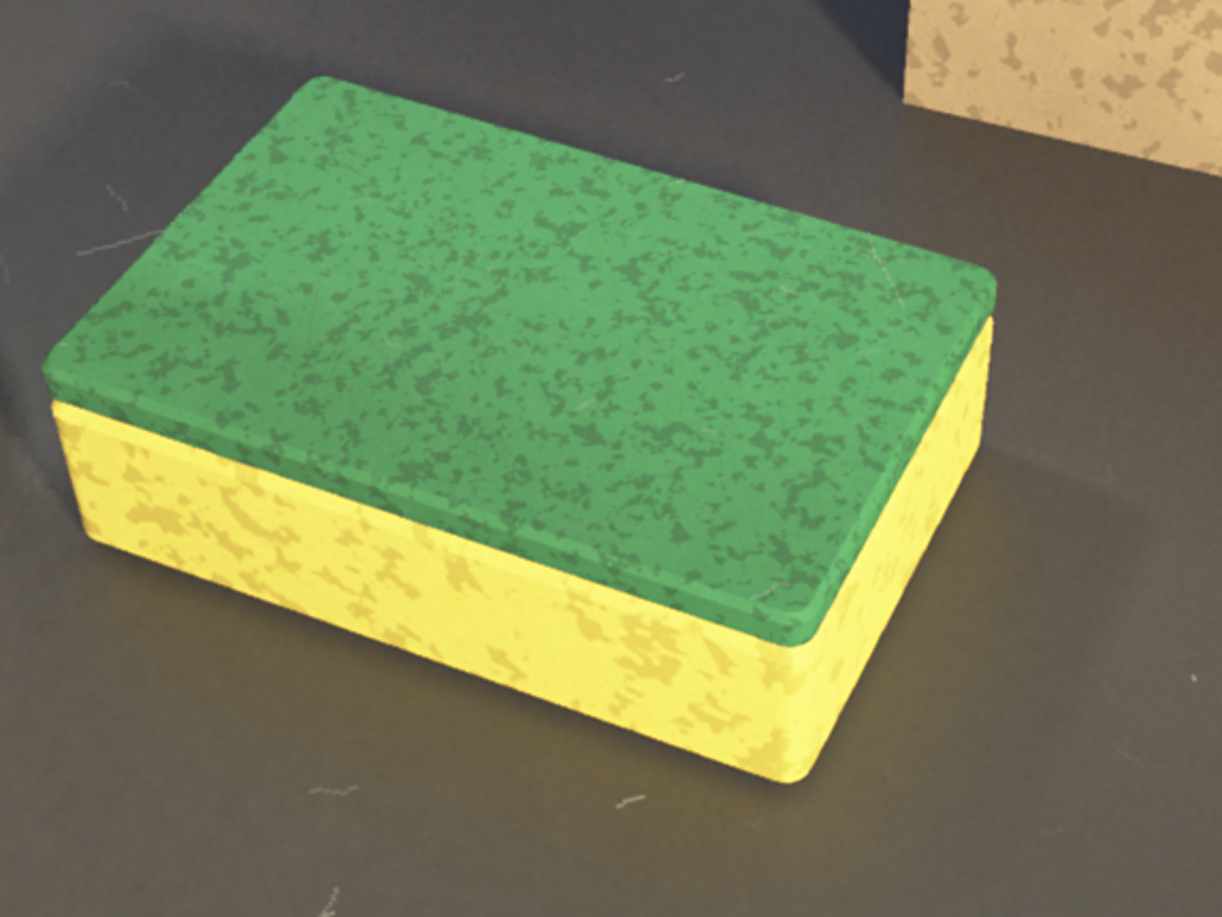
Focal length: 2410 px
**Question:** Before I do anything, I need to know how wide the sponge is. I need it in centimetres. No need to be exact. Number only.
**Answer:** 7

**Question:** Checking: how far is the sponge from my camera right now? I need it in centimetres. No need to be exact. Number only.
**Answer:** 29

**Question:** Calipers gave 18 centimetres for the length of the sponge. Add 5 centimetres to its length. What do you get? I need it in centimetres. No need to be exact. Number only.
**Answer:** 23

